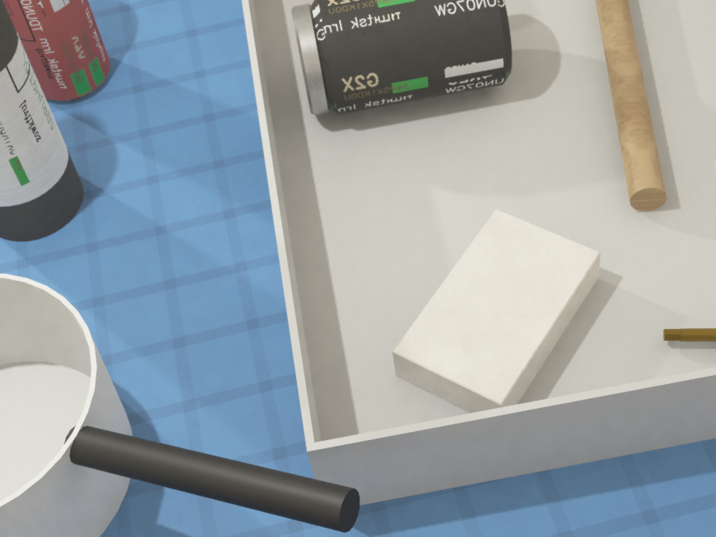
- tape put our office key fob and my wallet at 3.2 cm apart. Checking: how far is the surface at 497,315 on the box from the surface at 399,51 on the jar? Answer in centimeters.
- 21.3 centimeters
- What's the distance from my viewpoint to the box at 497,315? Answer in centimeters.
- 75.9 centimeters
